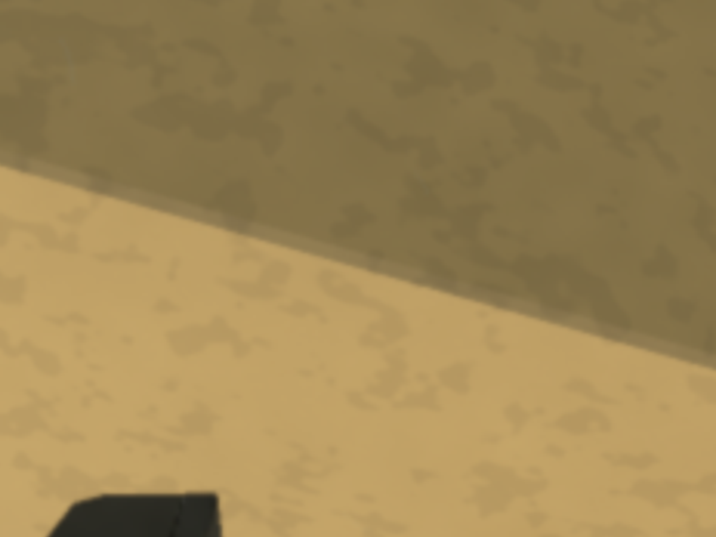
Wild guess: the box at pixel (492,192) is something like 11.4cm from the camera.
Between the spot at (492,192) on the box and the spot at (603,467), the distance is 2.5cm.
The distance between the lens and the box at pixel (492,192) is 13.5cm.
